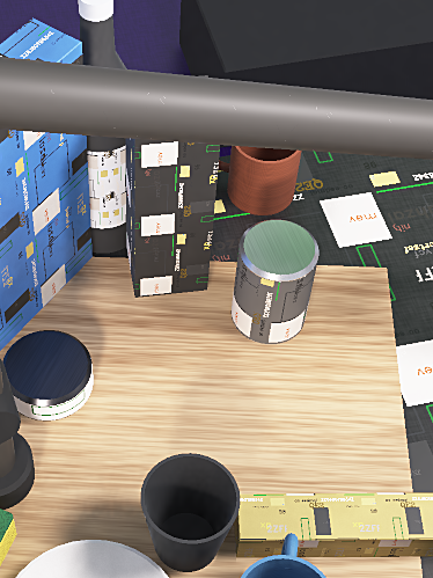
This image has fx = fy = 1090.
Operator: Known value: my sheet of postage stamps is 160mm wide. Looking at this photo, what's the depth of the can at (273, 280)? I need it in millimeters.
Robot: 995 millimeters
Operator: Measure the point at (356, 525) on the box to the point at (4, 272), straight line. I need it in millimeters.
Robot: 383 millimeters
